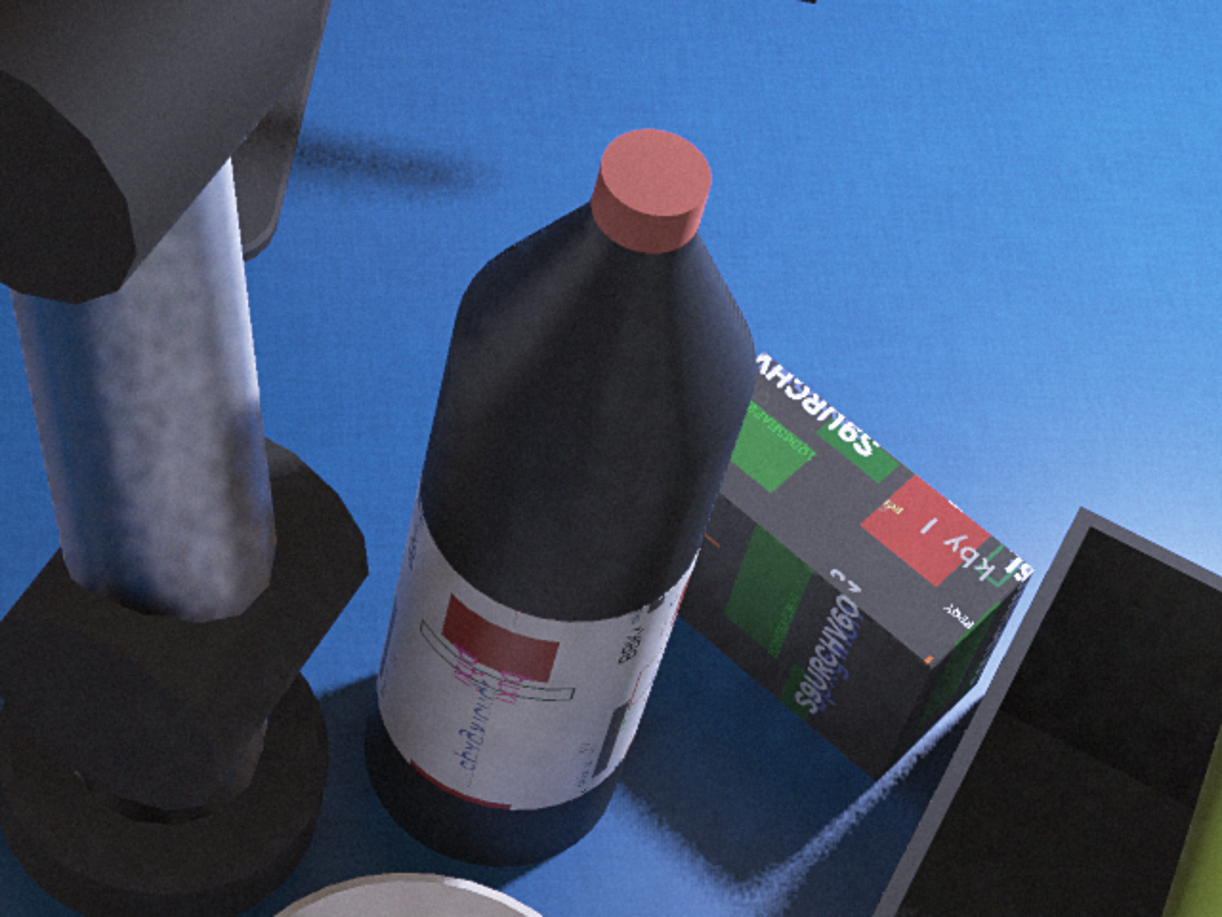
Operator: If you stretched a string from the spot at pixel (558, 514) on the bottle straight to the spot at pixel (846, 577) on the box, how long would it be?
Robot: About 7.6 inches
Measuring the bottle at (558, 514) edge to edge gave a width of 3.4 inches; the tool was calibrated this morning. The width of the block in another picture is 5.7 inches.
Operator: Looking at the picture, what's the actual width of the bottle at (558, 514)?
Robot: 3.4 inches
